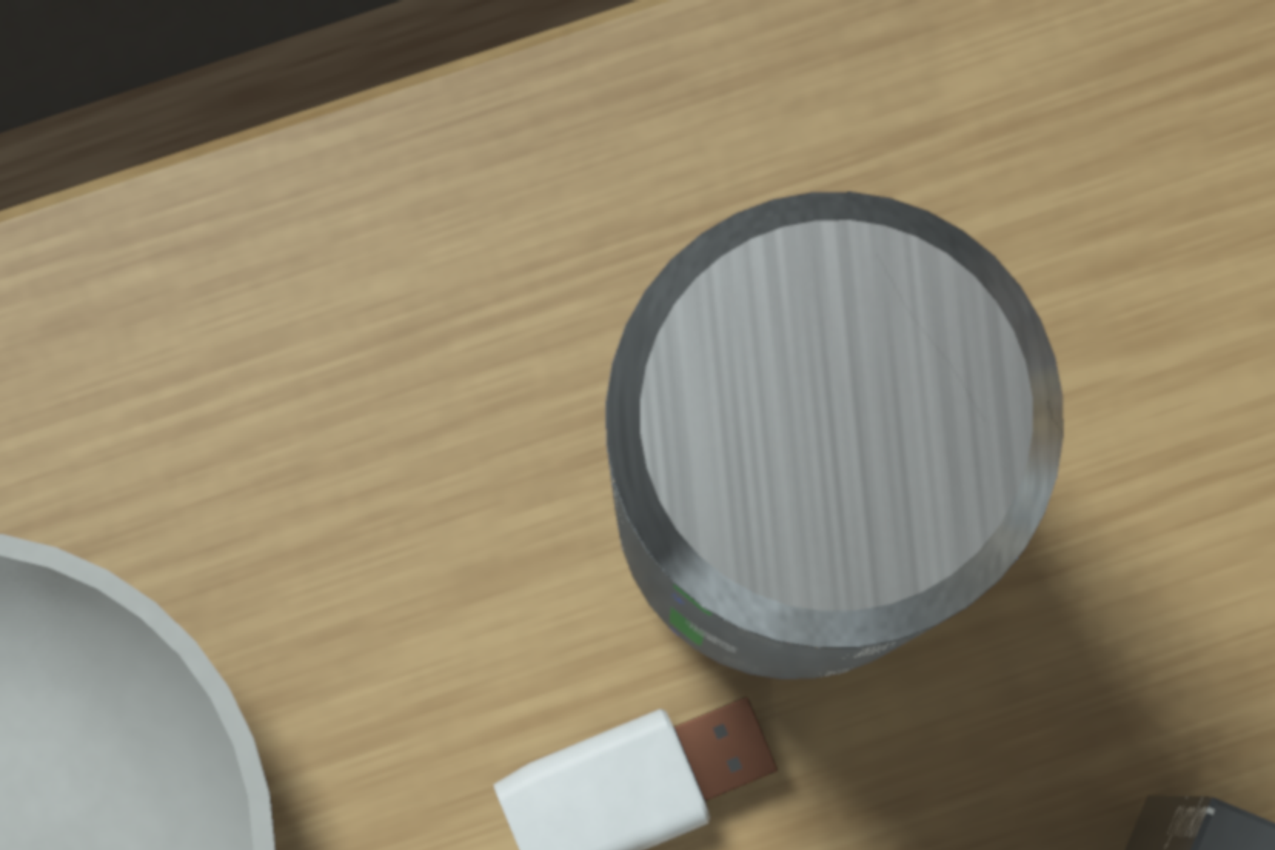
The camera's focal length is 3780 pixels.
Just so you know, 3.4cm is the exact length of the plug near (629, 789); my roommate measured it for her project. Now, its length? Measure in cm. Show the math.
Real span ~ 3.4 cm (as stated)
So the length is 3.4 cm.
